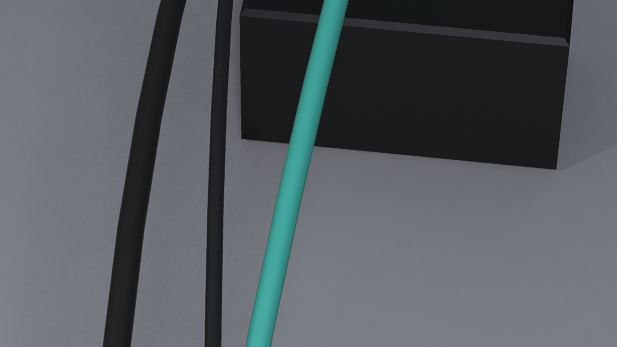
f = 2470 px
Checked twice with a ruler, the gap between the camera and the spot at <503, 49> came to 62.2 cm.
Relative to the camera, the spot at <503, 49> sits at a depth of 62.2 cm.
